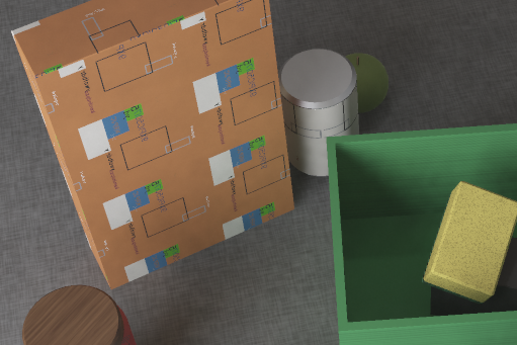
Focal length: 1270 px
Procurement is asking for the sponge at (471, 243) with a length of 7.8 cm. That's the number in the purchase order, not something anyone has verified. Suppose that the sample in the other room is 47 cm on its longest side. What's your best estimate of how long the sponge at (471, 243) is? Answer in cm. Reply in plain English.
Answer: 9.3 cm, roughly.
